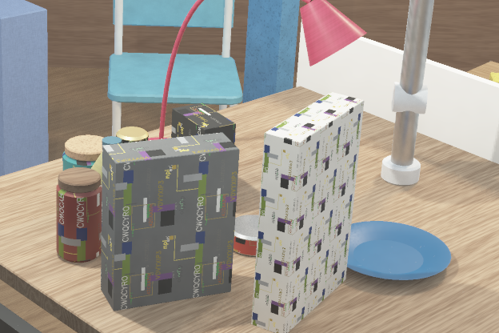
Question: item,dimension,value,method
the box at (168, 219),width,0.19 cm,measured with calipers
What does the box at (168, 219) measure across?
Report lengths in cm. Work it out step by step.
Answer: 0.19 cm can't be right, so I'll go by the picture.
Depth ≈ 167.2 cm
Opposite edges: (102, 220), (235, 222)
Size in pixels = √((235 − 102)² + (222 − 220)²) = 133 px
Focal length ≈ 1180 px
Real size = depth × size in pixels / focal length = 167.2 × 133 / 1180 = 18.8 cm
